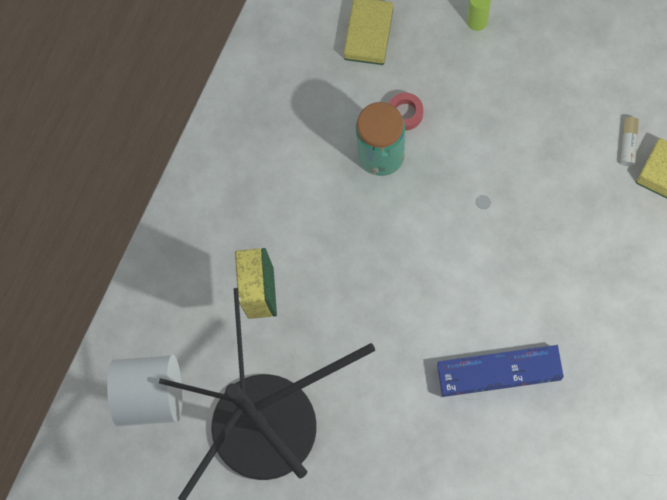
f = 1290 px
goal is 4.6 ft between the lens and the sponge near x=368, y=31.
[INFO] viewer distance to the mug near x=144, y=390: 5.2 ft
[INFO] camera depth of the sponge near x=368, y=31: 6.4 ft
